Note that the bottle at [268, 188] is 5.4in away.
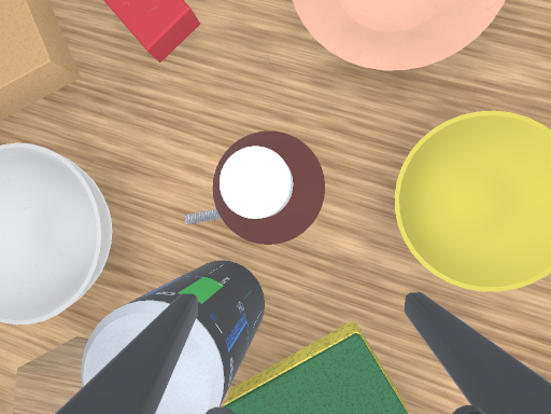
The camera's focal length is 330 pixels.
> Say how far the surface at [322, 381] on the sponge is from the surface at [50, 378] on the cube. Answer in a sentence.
The straight-line distance between the surface at [322, 381] on the sponge and the surface at [50, 378] on the cube is 7.1in.
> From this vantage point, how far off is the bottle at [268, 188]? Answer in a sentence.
Relative to the camera, the bottle at [268, 188] sits at a depth of 5.4in.
